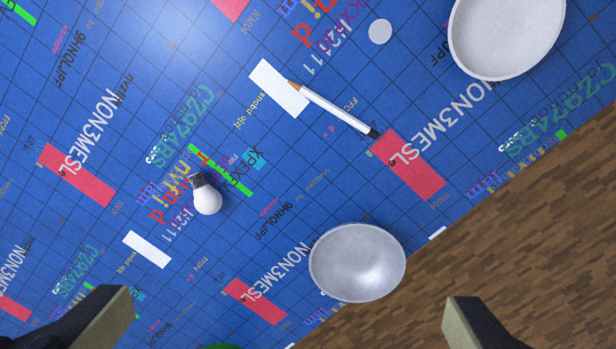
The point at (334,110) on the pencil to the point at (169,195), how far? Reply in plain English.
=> Straight-line distance, the point at (334,110) on the pencil to the point at (169,195): 218 mm.
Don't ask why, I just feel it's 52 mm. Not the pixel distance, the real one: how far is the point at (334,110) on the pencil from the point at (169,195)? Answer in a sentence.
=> A straight line from the point at (334,110) on the pencil to the point at (169,195) would be 218 mm long.
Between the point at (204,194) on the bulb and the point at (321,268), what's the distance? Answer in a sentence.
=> From the point at (204,194) on the bulb to the point at (321,268) it is 162 mm.
